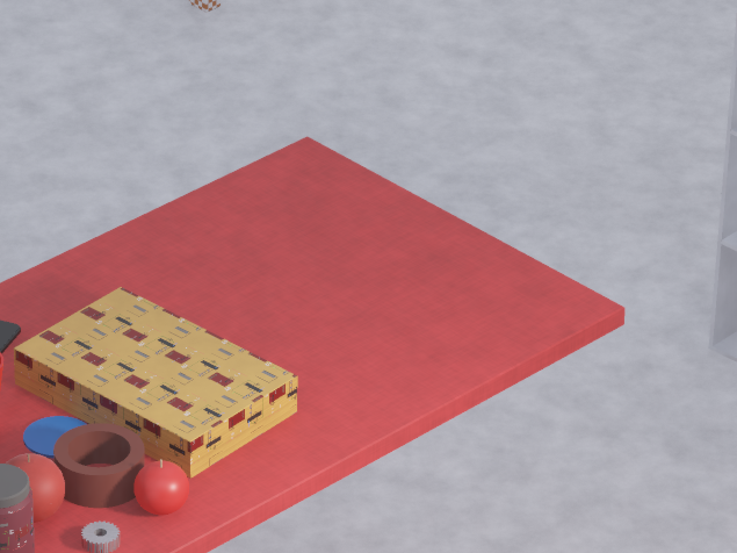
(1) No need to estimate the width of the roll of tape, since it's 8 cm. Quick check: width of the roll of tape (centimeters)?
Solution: 8 cm.
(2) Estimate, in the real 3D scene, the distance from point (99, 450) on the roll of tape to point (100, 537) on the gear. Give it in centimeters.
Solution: Roughly 13 cm.
